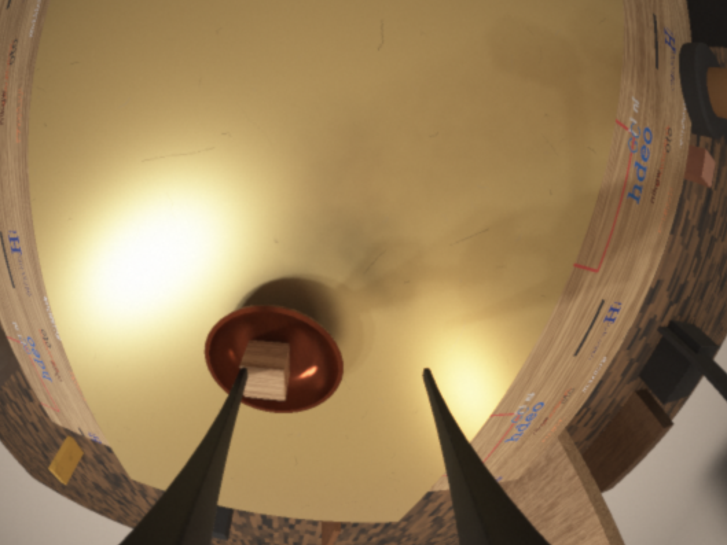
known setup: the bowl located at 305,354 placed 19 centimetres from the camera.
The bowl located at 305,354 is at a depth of 19 centimetres.
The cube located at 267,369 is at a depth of 15.9 centimetres.
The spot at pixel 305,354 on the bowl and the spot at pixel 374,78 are 16.7 centimetres apart.
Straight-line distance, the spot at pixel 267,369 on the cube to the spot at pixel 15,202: 25 centimetres.
